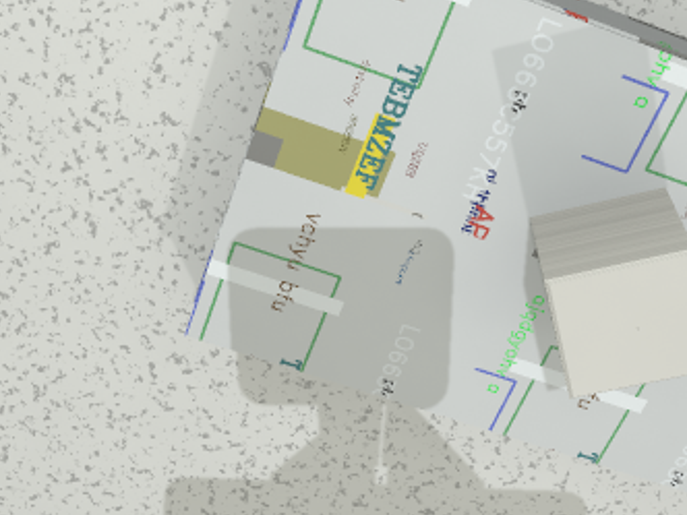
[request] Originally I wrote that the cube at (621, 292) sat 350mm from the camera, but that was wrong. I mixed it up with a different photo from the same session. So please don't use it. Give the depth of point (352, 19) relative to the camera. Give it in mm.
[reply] approximately 303mm
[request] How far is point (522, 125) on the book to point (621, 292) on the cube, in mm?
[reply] approximately 54mm
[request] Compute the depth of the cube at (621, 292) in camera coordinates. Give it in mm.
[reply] approximately 296mm
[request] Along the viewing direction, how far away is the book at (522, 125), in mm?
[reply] approximately 315mm
